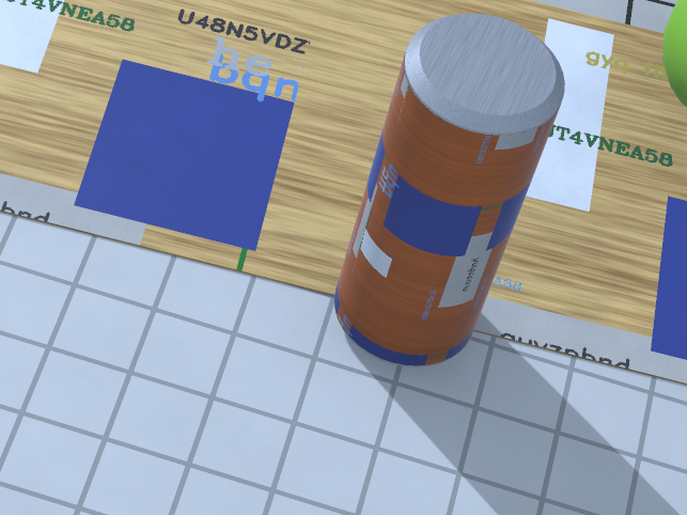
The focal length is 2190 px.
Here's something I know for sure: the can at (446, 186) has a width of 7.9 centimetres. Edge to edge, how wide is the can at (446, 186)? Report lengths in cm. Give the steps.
Physical size = 7.9 cm (as stated)
There's nothing to calculate: the width is 7.9 cm.
